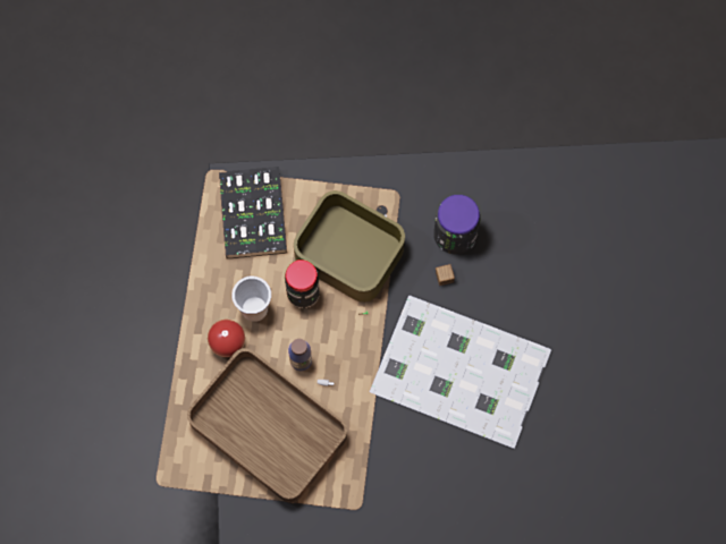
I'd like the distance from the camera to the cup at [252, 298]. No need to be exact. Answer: 10 feet.
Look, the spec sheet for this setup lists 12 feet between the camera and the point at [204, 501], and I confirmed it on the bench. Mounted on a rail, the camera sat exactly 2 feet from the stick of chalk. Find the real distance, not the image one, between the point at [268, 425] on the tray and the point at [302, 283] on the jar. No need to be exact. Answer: 1 foot.
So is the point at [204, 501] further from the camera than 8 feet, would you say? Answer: Yes.
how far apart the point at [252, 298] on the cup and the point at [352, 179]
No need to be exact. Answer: 1 foot.
